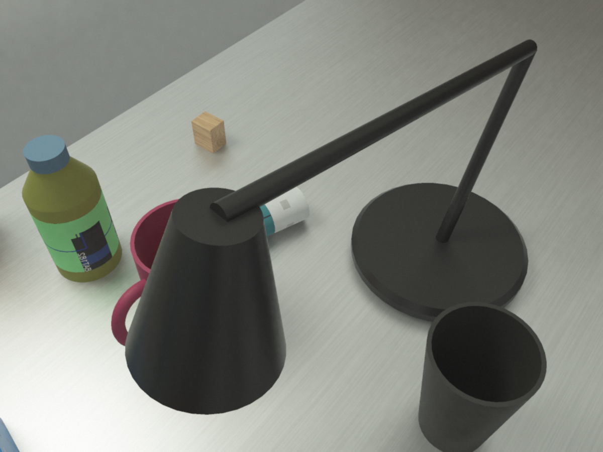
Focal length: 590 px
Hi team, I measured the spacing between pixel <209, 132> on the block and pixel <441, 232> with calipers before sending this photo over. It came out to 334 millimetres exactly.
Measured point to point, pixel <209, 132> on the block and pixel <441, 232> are 334 millimetres apart.
